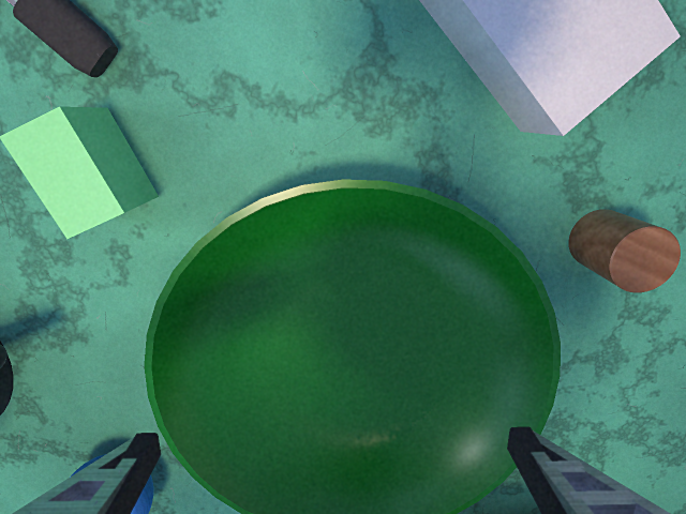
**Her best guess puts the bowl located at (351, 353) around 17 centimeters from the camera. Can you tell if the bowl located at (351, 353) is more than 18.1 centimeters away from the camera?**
yes

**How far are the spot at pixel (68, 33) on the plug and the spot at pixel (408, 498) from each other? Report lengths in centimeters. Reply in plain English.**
My estimate is 24.9 centimeters.

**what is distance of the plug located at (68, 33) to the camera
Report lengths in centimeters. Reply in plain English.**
Estimated at 16.1 centimeters.

